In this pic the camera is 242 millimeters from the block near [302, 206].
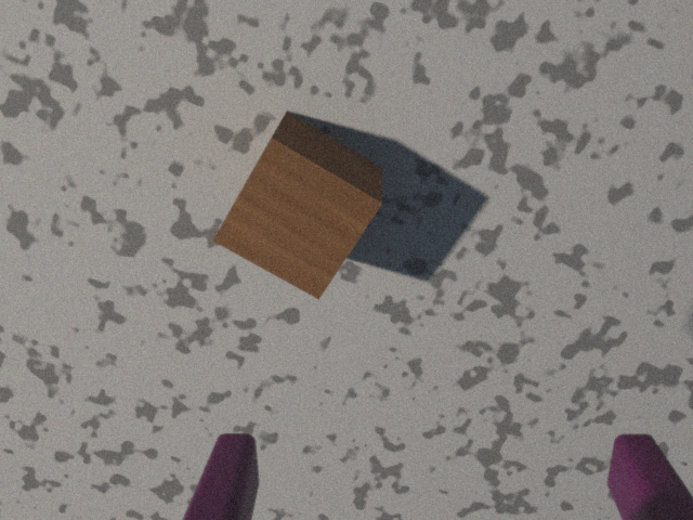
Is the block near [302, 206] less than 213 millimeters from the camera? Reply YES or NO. NO
